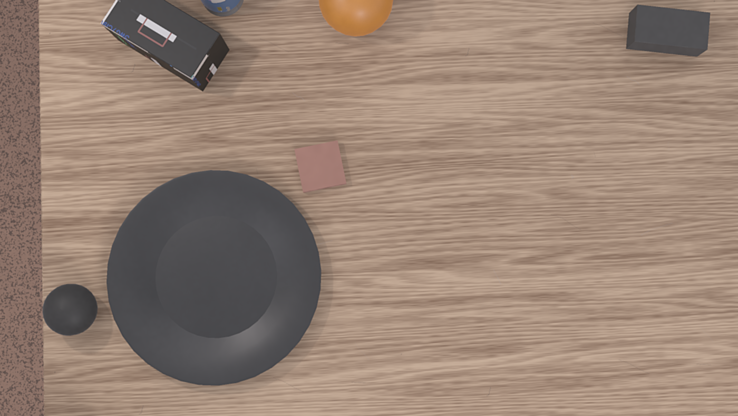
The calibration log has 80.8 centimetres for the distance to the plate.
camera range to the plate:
80.8 centimetres
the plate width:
21.4 centimetres
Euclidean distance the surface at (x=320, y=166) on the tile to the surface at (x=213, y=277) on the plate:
15.7 centimetres
